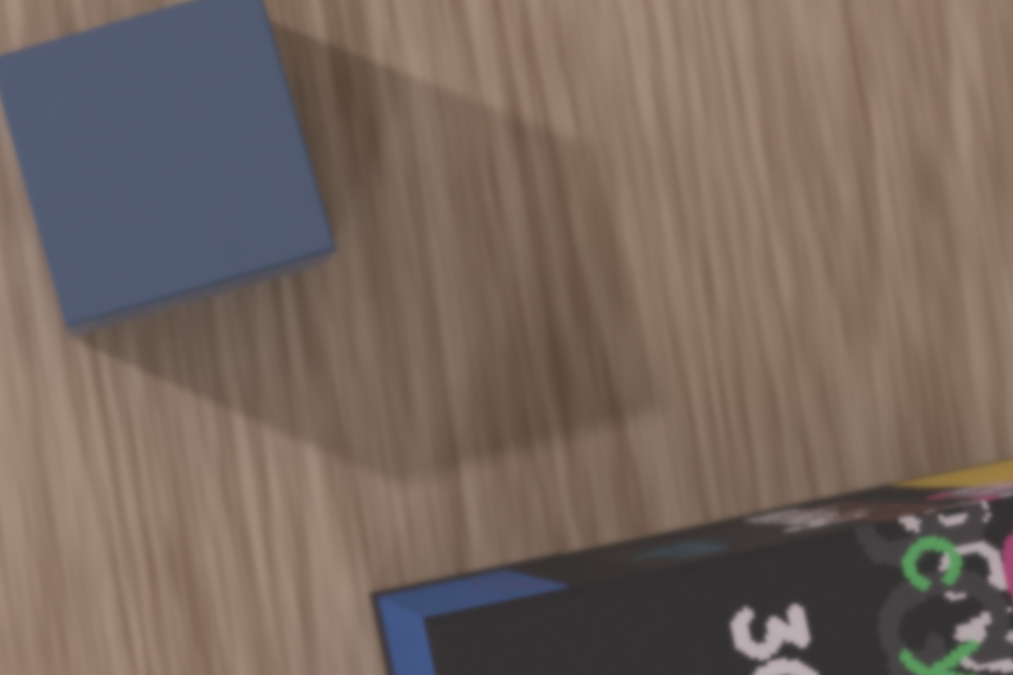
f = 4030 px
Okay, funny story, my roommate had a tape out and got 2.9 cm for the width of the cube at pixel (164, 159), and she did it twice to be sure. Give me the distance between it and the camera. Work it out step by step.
Physical size = 2.9 cm (given)
Endpoints: (29, 197), (298, 120)
Apparent size = sqrt((298 - 29)**2 + (197 - 120)**2) = 280 px
Distance from the camera = focal length * physical size / apparent size = 4030 * 2.9 / 280 = 41.7 cm
